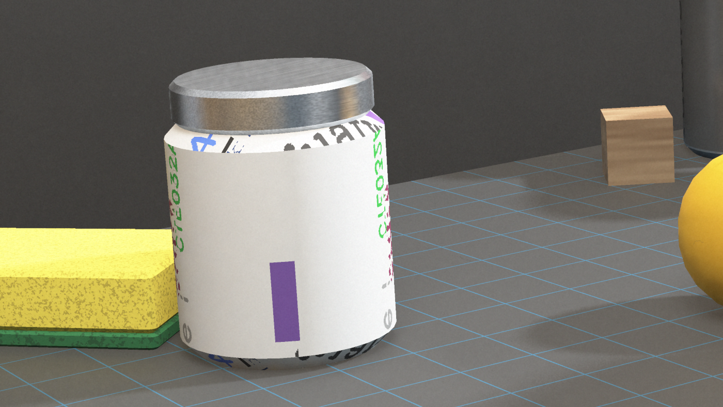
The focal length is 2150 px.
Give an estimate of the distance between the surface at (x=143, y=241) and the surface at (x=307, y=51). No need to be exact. 54 cm
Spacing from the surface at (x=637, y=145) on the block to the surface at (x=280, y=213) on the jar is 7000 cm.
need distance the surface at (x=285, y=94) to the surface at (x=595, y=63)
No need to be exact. 76 cm
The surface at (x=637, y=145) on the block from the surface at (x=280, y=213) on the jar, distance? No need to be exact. About 30 cm, going by the photo. Is 7000 cm a typo?
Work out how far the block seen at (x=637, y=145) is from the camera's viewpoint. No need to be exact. 99 cm
